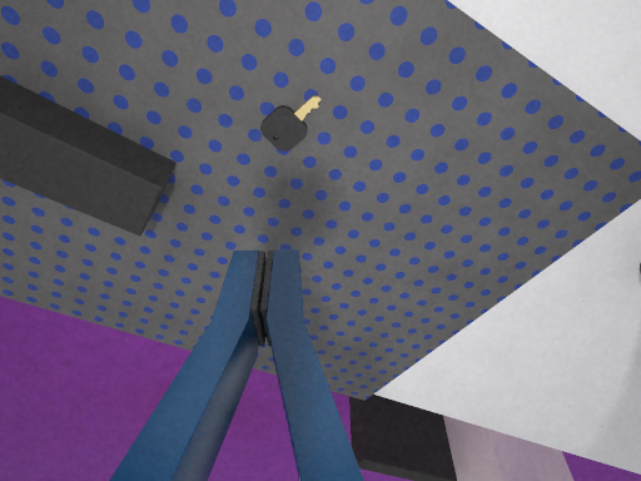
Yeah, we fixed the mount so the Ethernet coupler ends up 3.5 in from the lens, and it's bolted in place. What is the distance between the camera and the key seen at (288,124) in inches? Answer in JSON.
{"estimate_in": 10.4}
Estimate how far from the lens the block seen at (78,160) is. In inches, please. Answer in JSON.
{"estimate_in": 9.8}
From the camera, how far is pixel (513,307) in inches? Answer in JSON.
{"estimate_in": 15.7}
